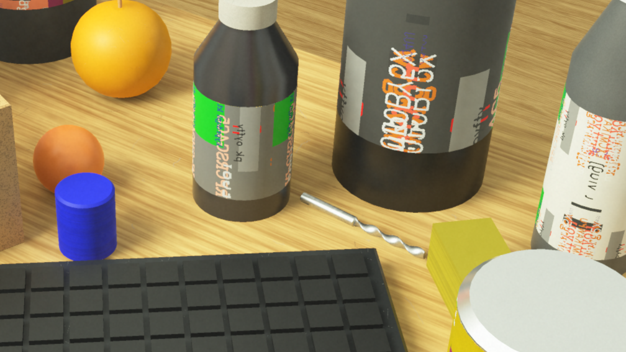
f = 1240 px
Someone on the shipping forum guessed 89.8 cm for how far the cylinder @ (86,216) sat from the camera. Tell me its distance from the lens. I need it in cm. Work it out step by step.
True span ≈ 4.5 cm
Edge pixels: (84, 172), (87, 259)
Span in pixels = sqrt((87 - 84)^2 + (259 - 172)^2) = 87 px
Depth = focal length * true span / span in pixels = 1240 * 4.5 / 87 = 64.1 cm
